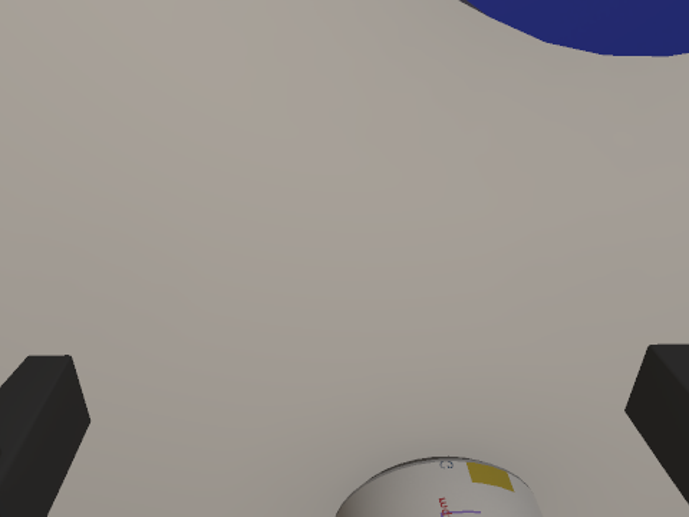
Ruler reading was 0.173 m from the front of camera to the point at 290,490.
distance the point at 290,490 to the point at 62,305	0.091 m
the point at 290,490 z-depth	0.173 m
